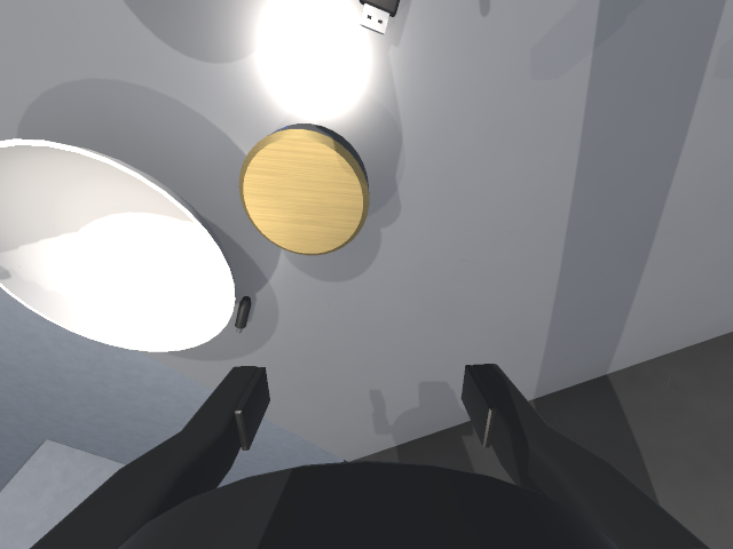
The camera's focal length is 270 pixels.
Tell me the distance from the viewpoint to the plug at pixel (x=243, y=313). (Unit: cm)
26.7 cm or so.
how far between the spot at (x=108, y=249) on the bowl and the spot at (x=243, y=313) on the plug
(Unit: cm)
Estimated: 12 cm.
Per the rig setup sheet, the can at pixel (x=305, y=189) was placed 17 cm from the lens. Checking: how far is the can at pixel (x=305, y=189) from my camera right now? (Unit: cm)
The answer is 17 cm.
